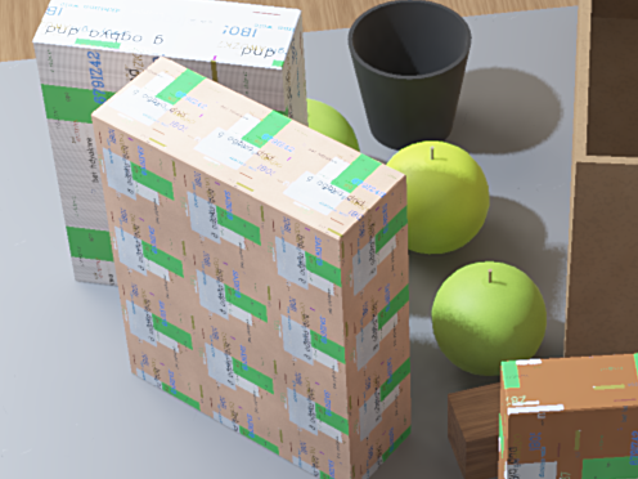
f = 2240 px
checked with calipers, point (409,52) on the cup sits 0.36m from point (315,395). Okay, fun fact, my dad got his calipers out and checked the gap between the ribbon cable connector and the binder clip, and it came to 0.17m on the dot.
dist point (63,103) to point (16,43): 1.31m
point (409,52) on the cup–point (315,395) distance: 0.36m
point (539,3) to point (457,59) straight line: 1.19m
